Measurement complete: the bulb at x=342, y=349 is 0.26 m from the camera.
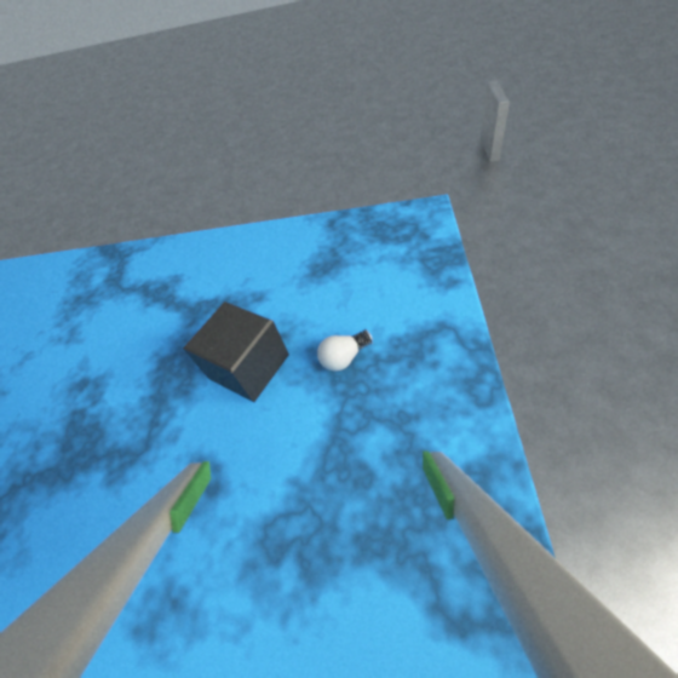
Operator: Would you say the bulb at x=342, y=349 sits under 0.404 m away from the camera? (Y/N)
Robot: Y.
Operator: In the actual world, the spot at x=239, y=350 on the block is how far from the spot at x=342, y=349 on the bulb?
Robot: About 0.065 m.
